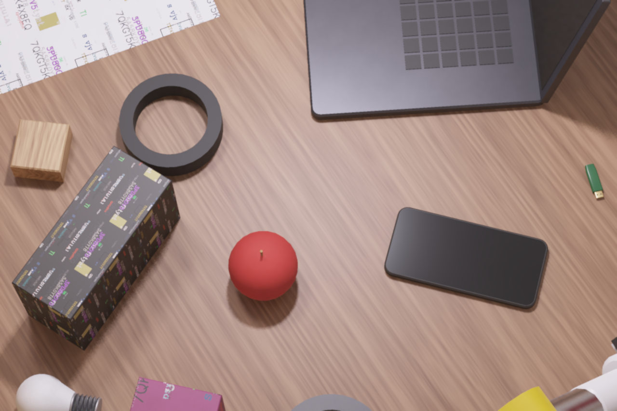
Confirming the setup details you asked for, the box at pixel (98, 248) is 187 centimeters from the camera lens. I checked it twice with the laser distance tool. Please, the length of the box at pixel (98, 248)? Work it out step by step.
Depth ≈ 187.0 cm (from the question)
Endpoints: (42, 324), (153, 169)
Span in the image = √((153 - 42)² + (324 - 169)²) = 191 px
Focal length ≈ 1830 px
Real span = depth × span in the image / focal length = 187.0 × 191 / 1830 = 19.5 cm
